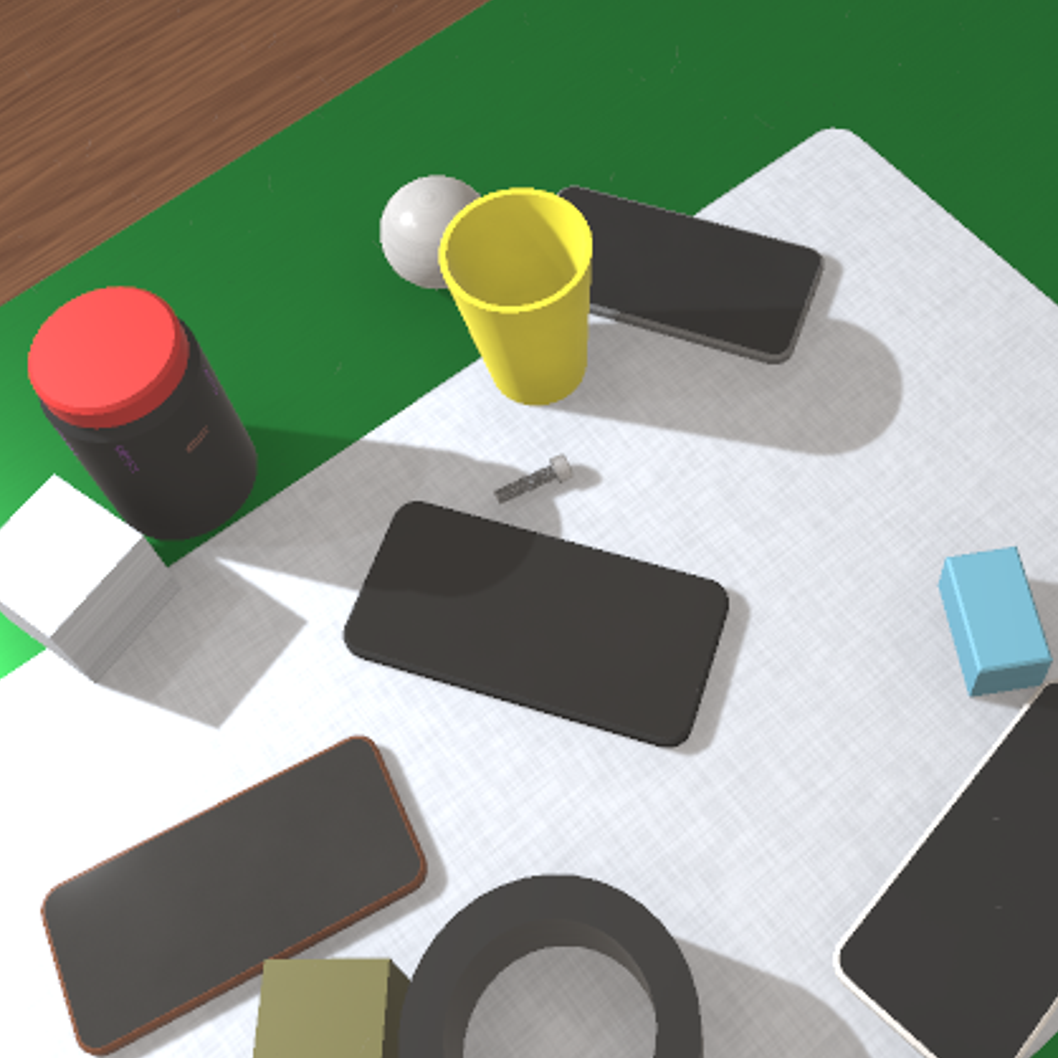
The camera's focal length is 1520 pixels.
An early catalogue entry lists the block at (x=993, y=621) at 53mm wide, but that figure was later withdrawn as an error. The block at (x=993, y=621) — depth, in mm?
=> 632
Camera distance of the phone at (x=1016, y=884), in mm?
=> 597
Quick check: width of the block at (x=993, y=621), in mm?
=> 36
